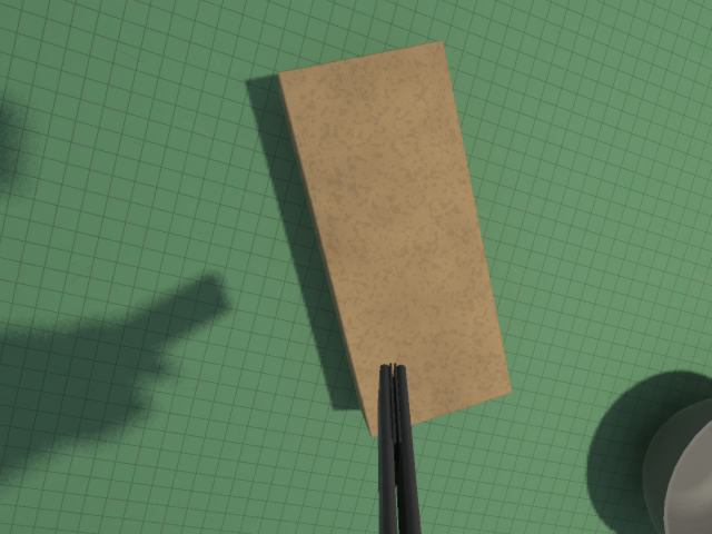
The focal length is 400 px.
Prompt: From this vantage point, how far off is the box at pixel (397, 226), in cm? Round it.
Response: 23 centimeters.

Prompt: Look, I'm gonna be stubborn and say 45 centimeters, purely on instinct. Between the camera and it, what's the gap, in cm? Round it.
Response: 23 centimeters.

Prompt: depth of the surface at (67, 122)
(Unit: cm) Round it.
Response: 24 centimeters.

